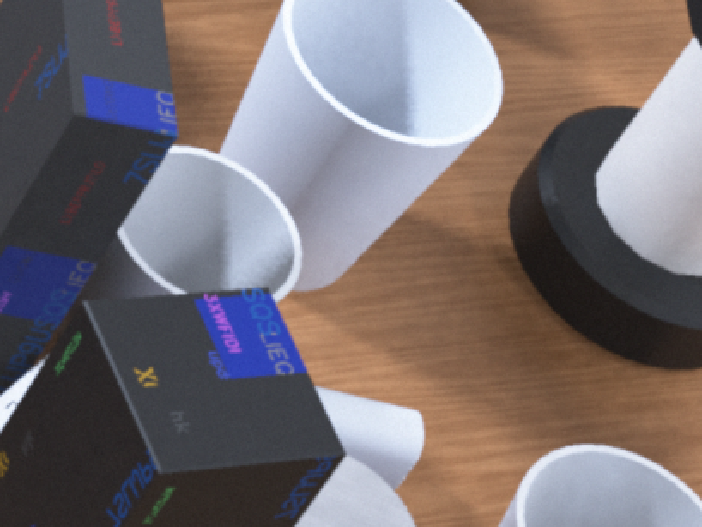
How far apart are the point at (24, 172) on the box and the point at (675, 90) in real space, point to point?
0.33 meters.
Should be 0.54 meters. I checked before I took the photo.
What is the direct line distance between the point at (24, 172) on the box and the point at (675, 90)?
0.54 meters.
